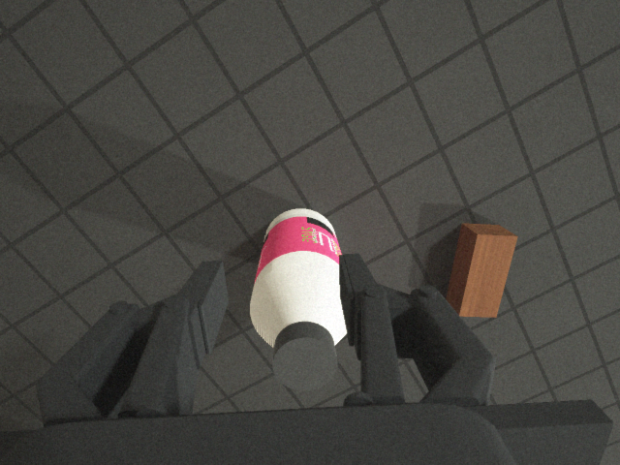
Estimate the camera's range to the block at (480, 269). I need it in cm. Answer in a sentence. The block at (480, 269) sits 29.6 cm from the camera.
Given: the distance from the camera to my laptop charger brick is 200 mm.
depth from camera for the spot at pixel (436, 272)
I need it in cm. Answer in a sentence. The range from the camera to the spot at pixel (436, 272) is 32.7 cm.
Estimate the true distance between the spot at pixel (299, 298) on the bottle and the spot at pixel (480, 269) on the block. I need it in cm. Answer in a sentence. The spot at pixel (299, 298) on the bottle and the spot at pixel (480, 269) on the block are 18.2 cm apart.
